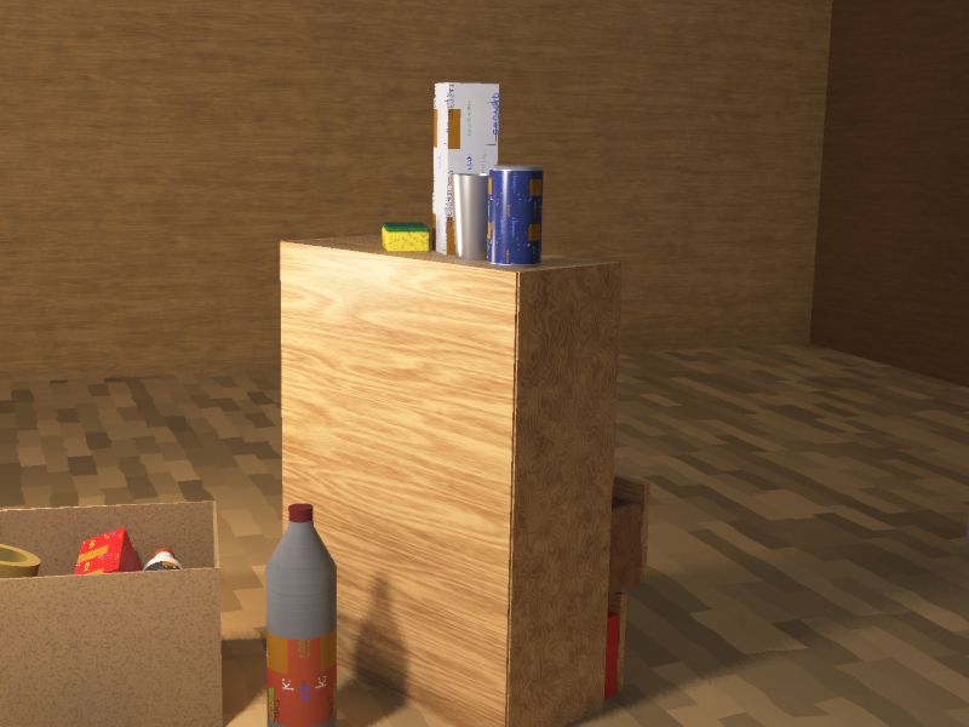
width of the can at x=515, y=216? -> 0.06 m
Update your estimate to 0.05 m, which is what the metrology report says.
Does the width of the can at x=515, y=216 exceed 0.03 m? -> yes
